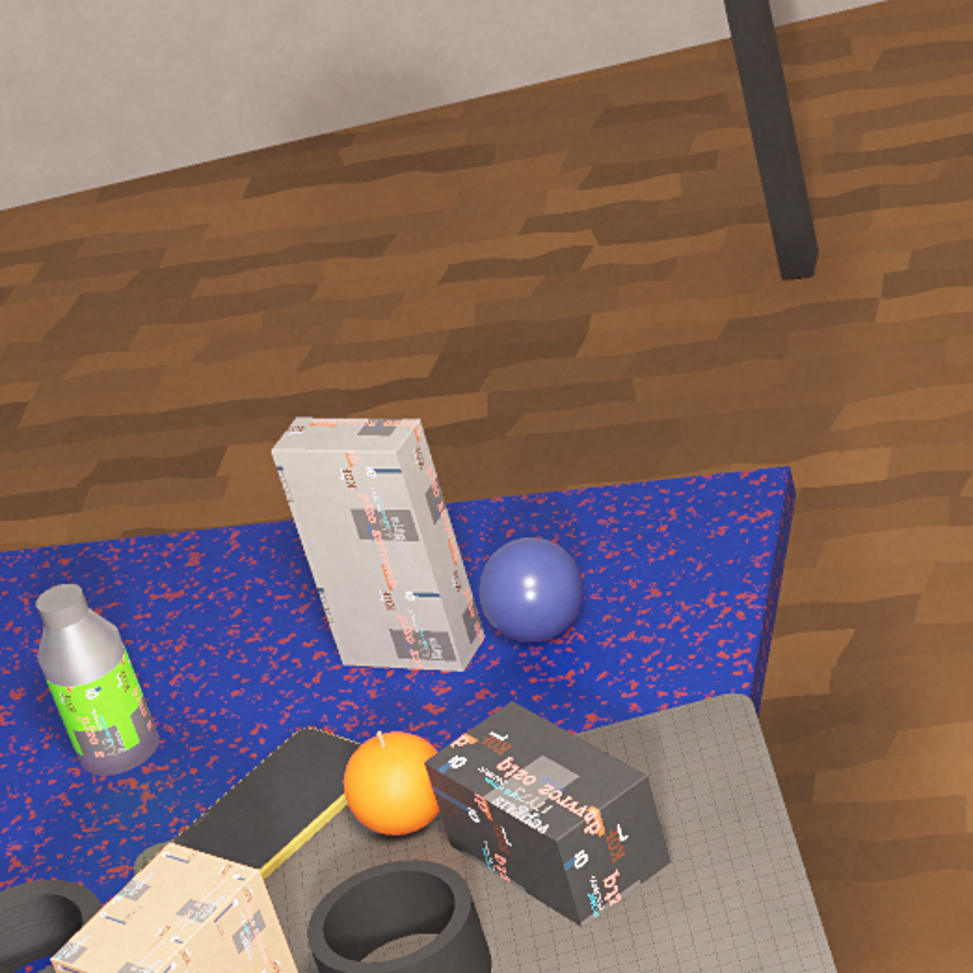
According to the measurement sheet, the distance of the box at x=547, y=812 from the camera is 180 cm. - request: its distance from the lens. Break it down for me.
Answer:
Distance from the camera = 180.0 cm (given)
No estimate is needed, so the answer is 180.0 cm.
